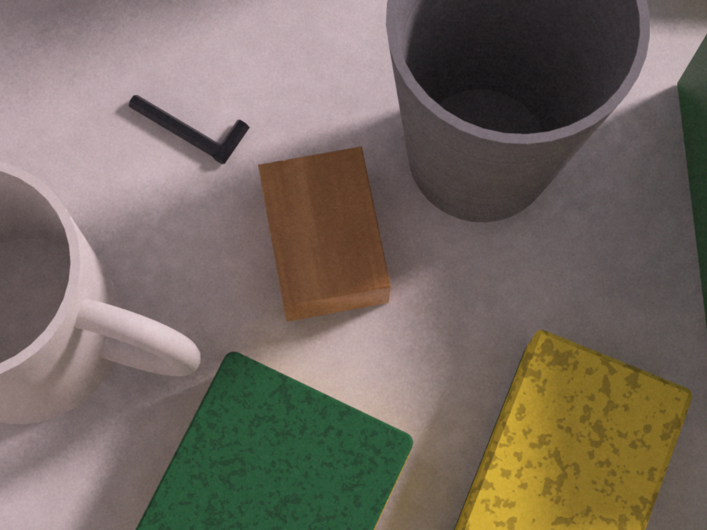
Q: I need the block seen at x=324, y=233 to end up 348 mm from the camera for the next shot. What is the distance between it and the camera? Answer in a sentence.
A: I'd estimate 467 mm.
